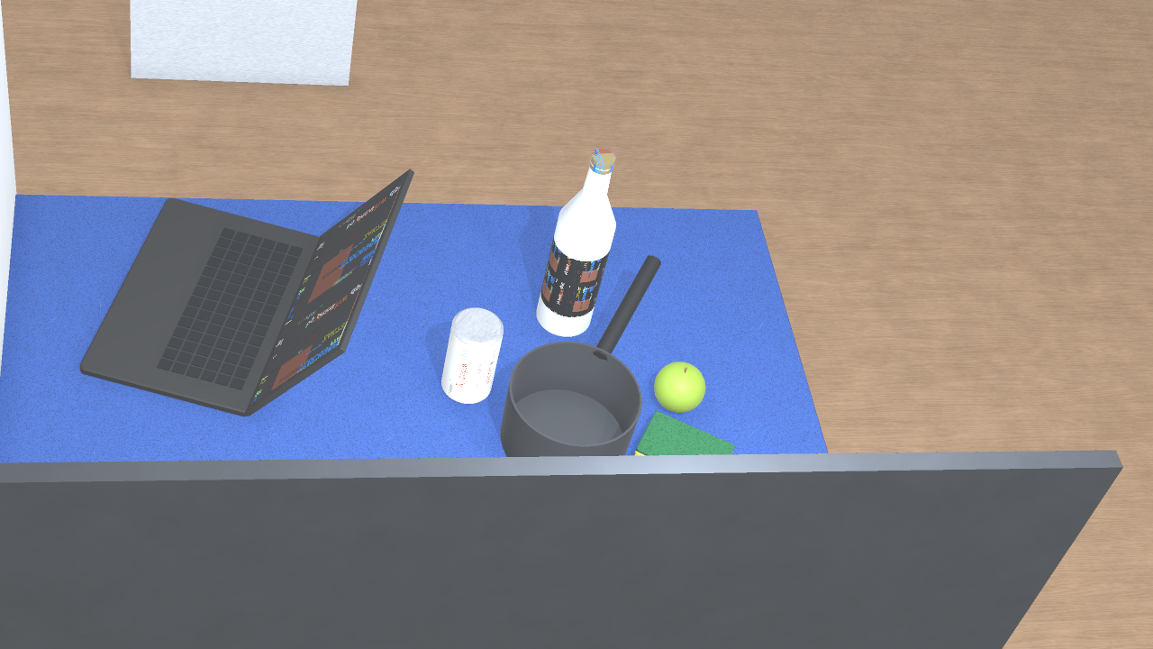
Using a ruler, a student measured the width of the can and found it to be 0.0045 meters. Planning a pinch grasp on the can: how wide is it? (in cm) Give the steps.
0.0045 meters can't be right, so I'll go by the picture.
Distance ≈ 223.5 cm
Opposite edges: (447, 350), (496, 360)
Size in pixels = sqrt((496 - 447)^2 + (360 - 350)^2) = 50 px
Focal length ≈ 1770 px
Real size = distance * size in pixels / focal length = 223.5 * 50 / 1770 = 6.3 cm
